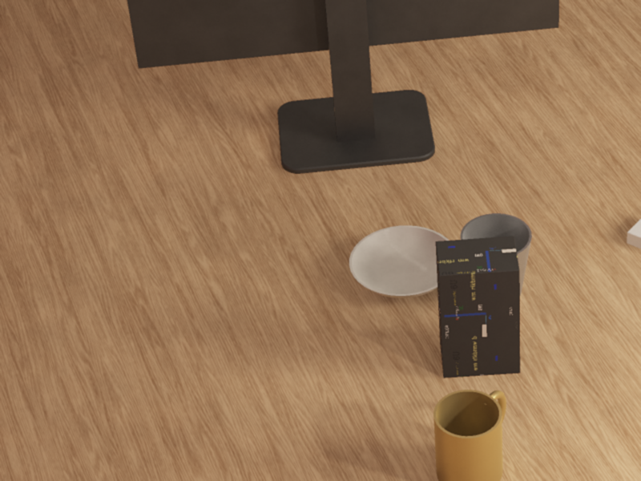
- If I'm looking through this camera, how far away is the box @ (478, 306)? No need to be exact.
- 215 cm.
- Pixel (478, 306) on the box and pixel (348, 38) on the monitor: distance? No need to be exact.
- 51 cm.
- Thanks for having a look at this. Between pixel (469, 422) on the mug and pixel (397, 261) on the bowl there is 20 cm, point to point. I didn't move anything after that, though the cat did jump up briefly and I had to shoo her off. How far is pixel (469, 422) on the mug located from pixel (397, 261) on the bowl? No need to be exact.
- 20 cm.
